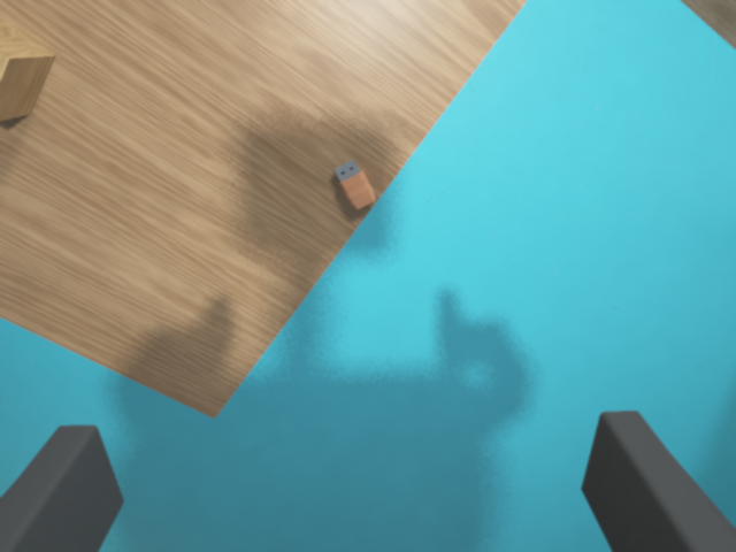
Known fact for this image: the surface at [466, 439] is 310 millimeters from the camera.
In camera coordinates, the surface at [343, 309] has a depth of 263 millimeters.
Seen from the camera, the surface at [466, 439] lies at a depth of 310 millimeters.
